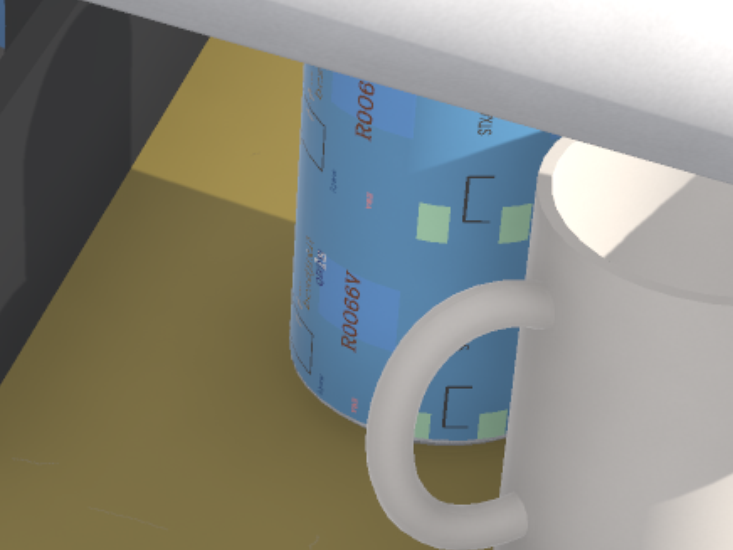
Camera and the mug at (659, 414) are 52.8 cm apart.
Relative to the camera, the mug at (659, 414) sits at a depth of 52.8 cm.
